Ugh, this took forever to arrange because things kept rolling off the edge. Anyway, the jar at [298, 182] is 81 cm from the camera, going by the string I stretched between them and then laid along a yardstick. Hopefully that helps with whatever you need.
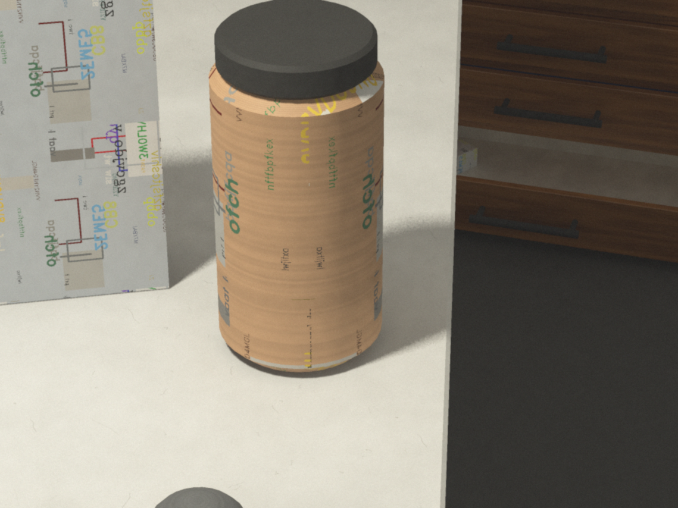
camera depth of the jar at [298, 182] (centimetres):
81
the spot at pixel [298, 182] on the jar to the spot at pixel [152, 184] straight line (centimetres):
10.6
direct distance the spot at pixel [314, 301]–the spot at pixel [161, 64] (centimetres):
31.4
